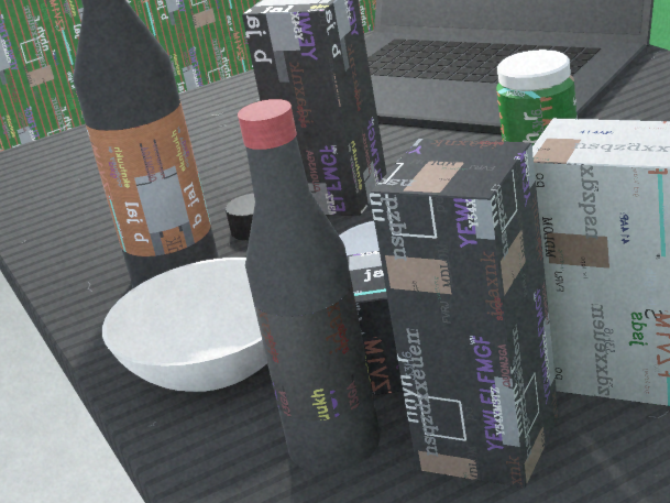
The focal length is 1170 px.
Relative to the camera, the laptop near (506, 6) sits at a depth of 135 cm.
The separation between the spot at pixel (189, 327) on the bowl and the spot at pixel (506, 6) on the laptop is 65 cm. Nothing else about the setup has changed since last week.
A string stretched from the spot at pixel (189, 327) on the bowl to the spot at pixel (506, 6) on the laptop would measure 65 cm.
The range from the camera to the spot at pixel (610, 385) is 75 cm.
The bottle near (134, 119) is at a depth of 90 cm.
